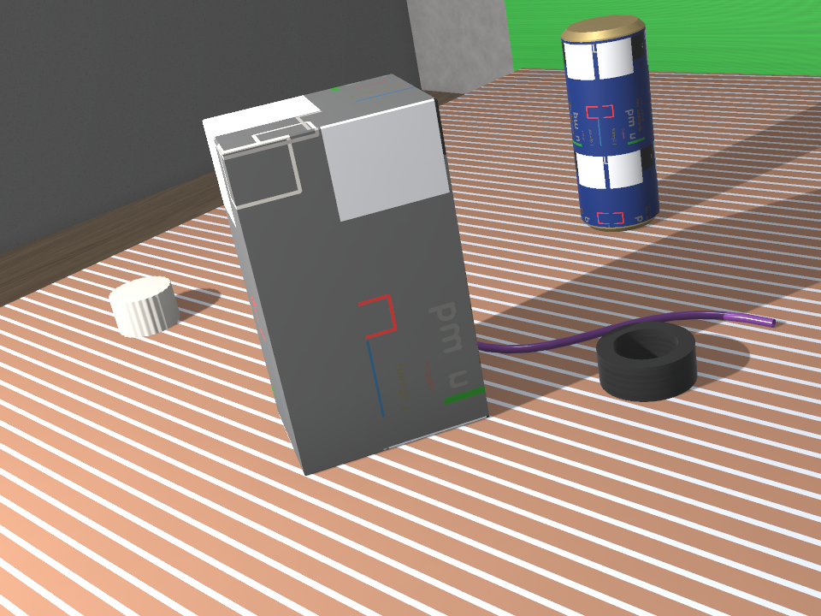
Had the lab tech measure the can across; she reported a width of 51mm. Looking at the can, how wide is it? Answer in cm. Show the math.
Real size = 5.1 cm (given)
So the width is 5.1 cm.
